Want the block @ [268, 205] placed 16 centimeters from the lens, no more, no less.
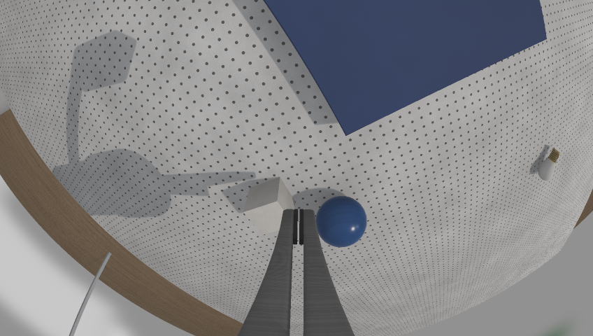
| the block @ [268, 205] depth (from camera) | 17 centimeters |
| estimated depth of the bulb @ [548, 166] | 16 centimeters |
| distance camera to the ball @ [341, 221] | 17 centimeters |
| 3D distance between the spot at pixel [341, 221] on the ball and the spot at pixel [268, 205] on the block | 6 centimeters |
